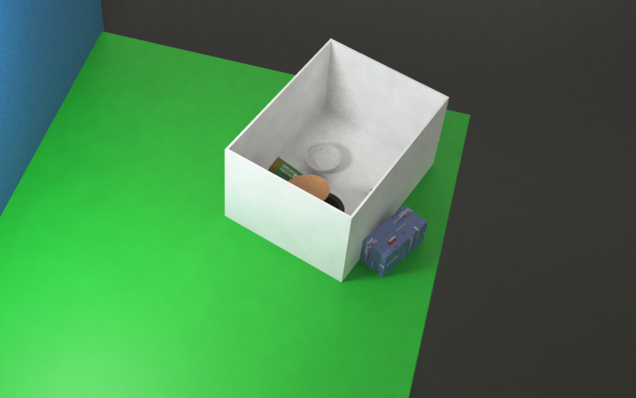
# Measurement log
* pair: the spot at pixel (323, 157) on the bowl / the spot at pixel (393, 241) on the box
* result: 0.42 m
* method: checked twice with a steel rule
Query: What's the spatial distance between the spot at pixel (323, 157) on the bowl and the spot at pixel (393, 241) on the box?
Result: 0.42 m.
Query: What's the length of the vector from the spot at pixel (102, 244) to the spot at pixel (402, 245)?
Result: 0.84 m.
